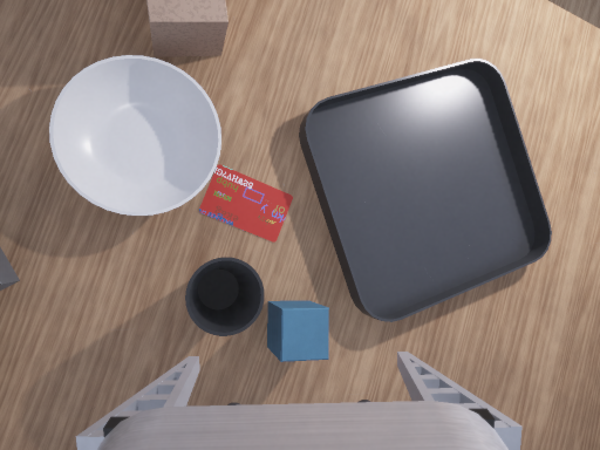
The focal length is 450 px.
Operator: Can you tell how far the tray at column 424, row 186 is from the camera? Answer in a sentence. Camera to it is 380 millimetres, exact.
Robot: The camera sees the tray at column 424, row 186 at a depth of 380 millimetres.
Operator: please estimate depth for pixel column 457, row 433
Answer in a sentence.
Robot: Along the camera's viewing axis, pixel column 457, row 433 is 73 millimetres out.
